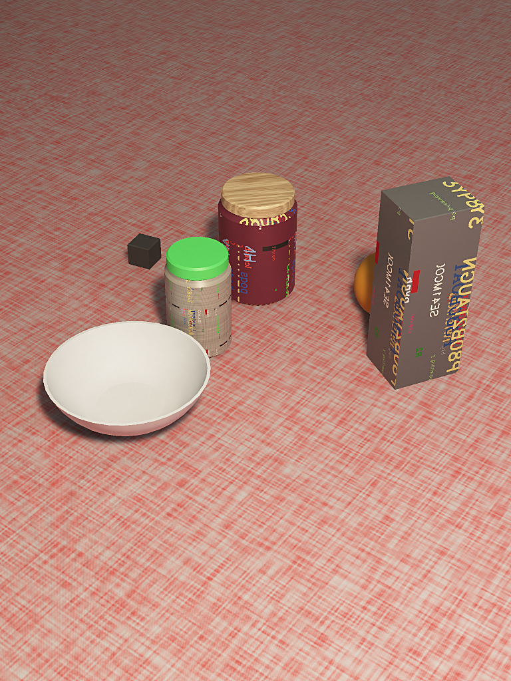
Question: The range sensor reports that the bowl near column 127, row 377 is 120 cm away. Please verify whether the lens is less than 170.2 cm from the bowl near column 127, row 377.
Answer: Yep.

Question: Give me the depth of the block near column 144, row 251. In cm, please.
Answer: 137.4 cm.

